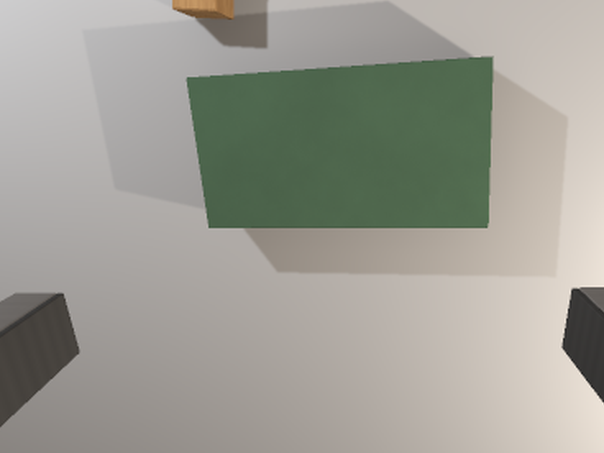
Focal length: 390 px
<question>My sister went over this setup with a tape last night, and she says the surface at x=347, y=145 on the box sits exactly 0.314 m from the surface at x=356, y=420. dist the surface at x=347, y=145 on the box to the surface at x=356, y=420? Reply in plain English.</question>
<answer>It comes to 0.314 m.</answer>
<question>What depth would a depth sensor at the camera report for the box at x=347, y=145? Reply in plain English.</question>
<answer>0.316 m from the camera.</answer>
